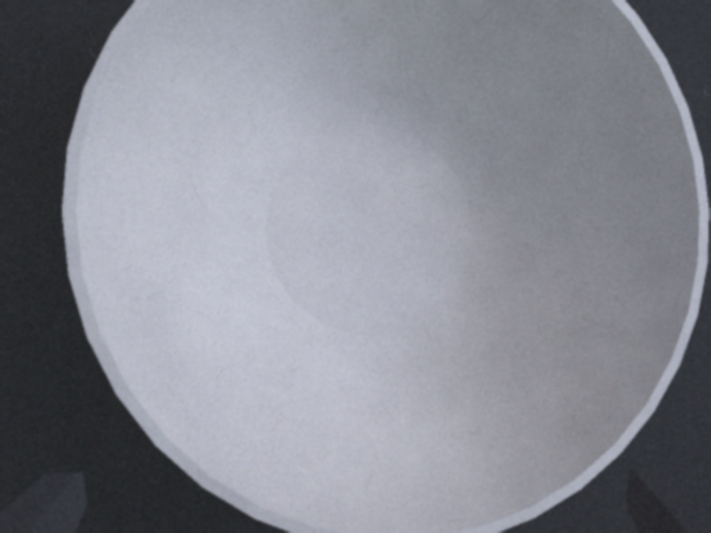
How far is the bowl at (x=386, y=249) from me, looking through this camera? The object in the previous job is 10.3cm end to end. 22.9cm
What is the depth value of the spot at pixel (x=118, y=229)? 18cm
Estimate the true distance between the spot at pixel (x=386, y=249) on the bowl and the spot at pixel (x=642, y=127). 8.7cm
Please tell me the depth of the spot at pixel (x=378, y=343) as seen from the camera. 22.6cm
